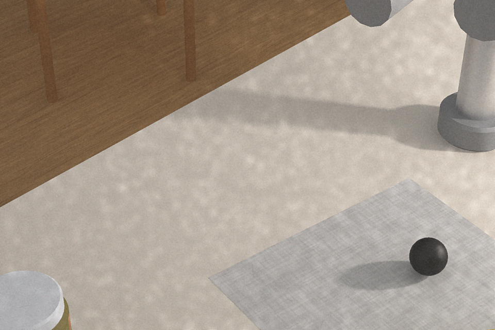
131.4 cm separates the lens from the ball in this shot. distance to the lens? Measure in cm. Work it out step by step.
Depth: about 131.4 cm (from the question)
Answer: 131.4 cm
